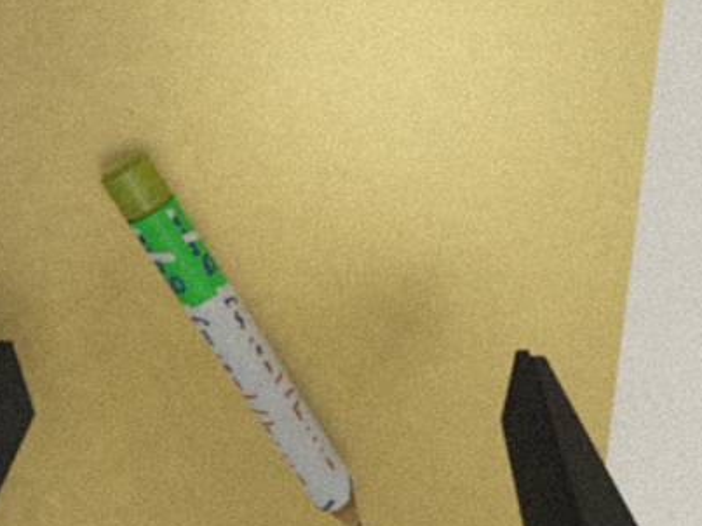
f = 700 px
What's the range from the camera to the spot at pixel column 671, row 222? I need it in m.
0.139
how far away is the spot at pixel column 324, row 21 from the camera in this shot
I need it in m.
0.112
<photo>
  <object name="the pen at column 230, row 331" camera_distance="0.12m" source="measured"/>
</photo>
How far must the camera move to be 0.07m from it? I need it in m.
0.05
